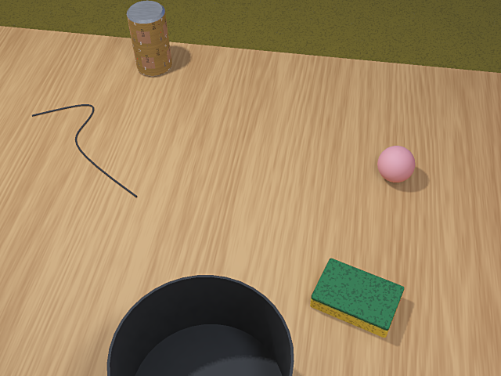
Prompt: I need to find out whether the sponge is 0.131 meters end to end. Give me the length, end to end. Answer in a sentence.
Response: The overall length of the sponge works out to 0.105 meters.

